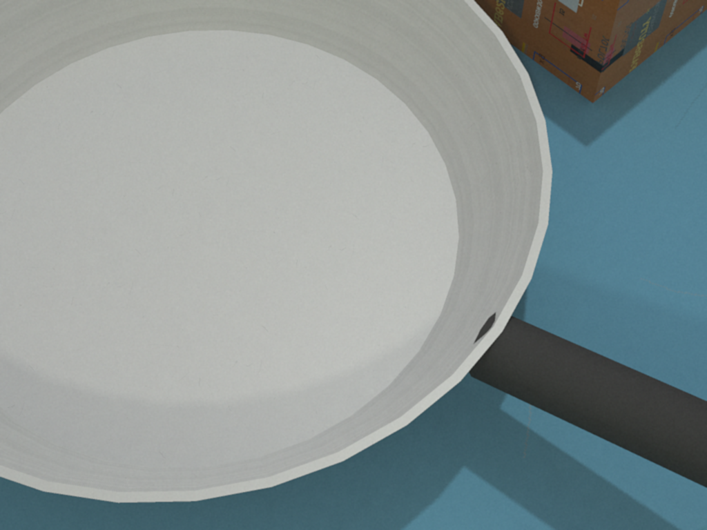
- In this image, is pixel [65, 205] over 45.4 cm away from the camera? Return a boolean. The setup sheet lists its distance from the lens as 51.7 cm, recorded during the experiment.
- true
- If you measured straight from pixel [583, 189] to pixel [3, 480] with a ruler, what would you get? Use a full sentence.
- Between pixel [583, 189] and pixel [3, 480], the distance is 27.8 cm.
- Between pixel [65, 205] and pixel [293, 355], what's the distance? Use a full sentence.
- Taking depth into account, pixel [65, 205] and pixel [293, 355] are 12.8 cm apart.
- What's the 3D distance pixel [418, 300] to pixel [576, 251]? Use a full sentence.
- A string stretched from pixel [418, 300] to pixel [576, 251] would measure 7.6 cm.
